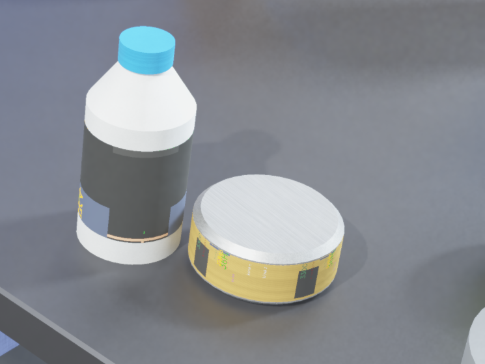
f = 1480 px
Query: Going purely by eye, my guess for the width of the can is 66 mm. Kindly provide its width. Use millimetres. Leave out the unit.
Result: 83
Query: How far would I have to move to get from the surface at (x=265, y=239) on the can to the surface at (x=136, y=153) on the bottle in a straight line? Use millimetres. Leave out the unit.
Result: 85
